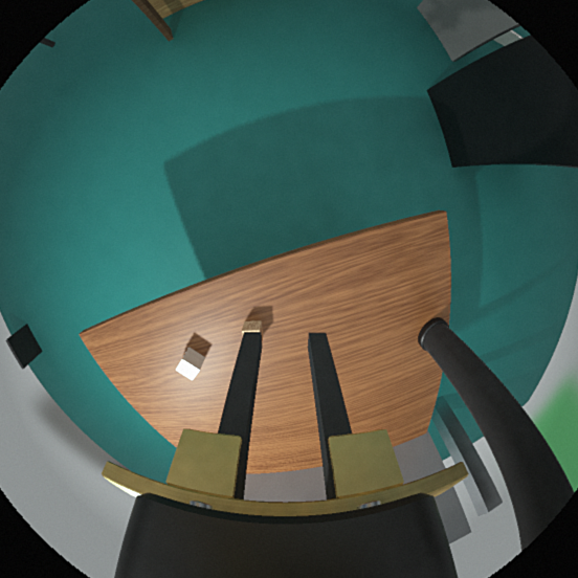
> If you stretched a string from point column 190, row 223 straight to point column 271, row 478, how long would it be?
50.4 inches
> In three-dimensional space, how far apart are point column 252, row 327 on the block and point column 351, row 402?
14.6 inches
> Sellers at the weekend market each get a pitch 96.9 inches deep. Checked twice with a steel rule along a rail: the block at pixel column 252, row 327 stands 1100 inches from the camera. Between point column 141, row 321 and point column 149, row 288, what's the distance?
32.9 inches
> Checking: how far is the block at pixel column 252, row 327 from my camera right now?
That 1100 inches doesn't fit this picture. I'd estimate 16.2 inches.
